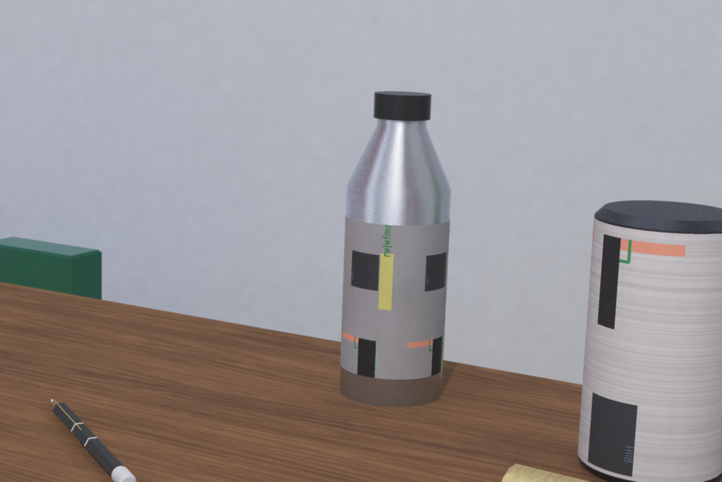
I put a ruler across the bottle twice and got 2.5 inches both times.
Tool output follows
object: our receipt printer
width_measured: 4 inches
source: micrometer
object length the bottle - 7.5 inches.
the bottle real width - 2.5 inches.
